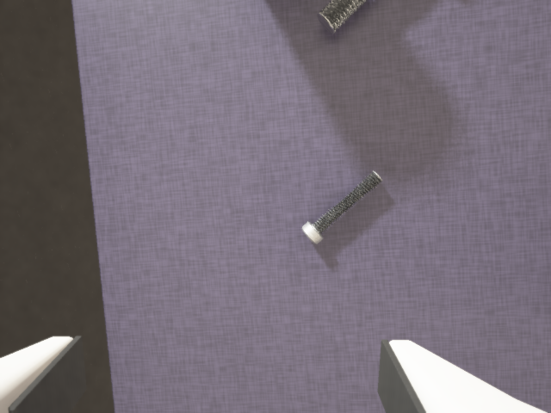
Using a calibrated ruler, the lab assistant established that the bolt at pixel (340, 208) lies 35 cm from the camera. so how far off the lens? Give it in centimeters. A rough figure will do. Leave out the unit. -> 35
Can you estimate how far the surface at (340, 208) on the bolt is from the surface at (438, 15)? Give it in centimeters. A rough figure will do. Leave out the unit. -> 19
